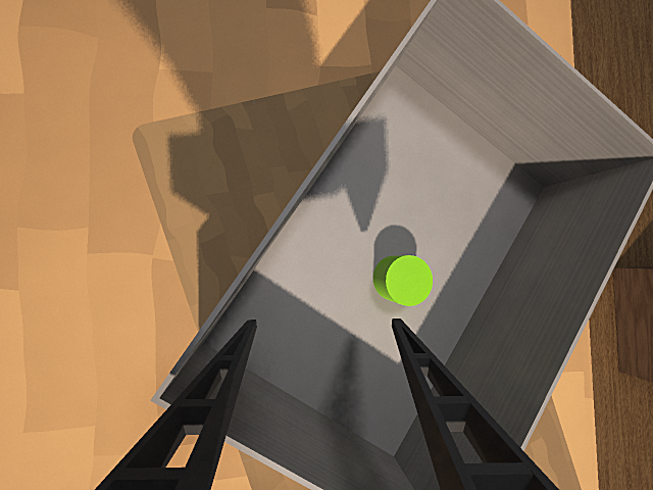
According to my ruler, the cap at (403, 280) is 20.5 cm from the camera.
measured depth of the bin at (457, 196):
24.5 cm
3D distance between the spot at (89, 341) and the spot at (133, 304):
3.5 cm
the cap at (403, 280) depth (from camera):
20.5 cm
